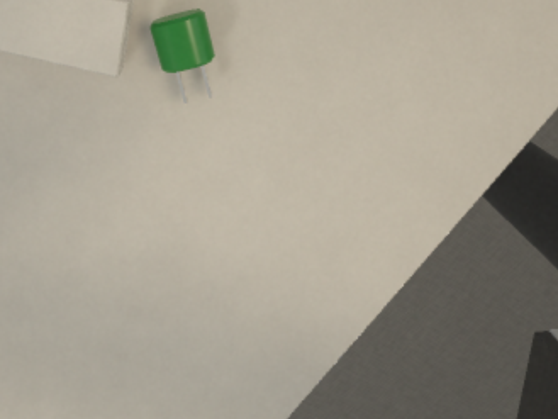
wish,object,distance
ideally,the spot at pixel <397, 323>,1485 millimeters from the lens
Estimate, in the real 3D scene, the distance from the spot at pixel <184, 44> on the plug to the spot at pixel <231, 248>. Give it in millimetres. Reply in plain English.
Roughly 126 millimeters in a straight line.
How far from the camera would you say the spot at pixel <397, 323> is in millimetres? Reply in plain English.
That's 1149 millimeters.
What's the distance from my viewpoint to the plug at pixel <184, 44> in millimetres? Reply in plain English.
I'd estimate 278 millimeters.
